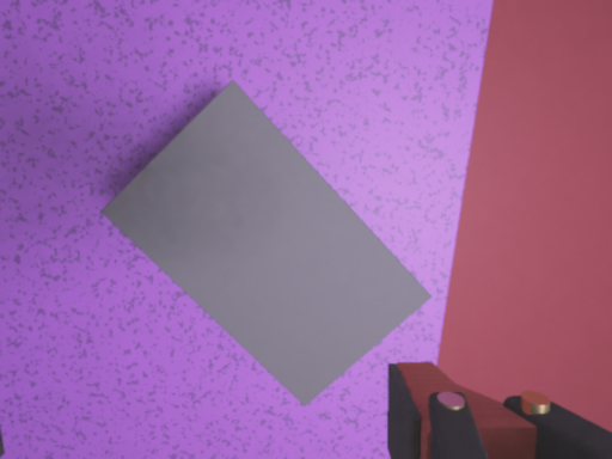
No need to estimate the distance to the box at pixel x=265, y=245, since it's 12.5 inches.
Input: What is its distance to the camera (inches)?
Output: 12.5 inches
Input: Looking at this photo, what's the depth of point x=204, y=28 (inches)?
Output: Approx. 14.7 inches
